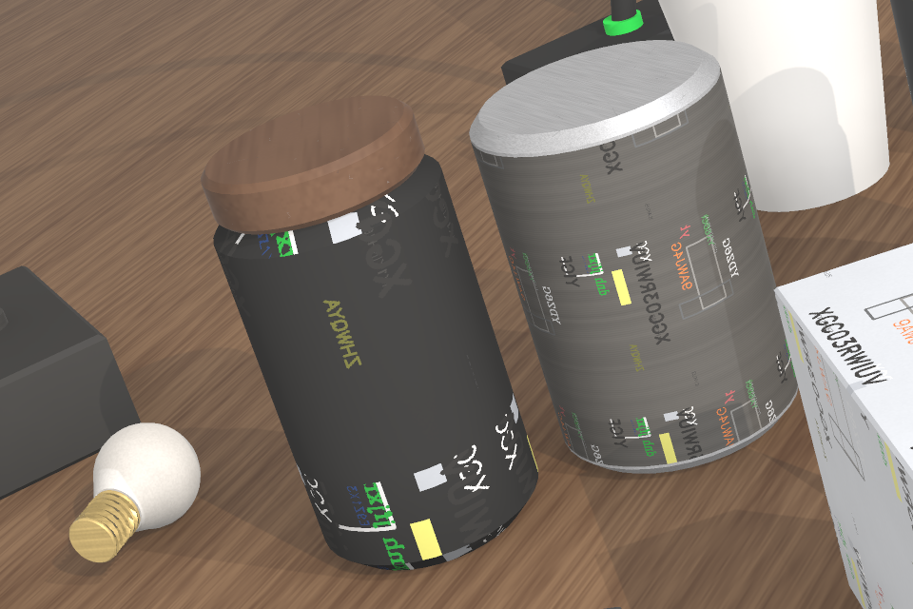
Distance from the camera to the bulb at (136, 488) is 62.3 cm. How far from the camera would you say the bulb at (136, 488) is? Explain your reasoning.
Distance from the camera ≈ 62.3 cm, as given
There's nothing to calculate: the depth is 62.3 cm.
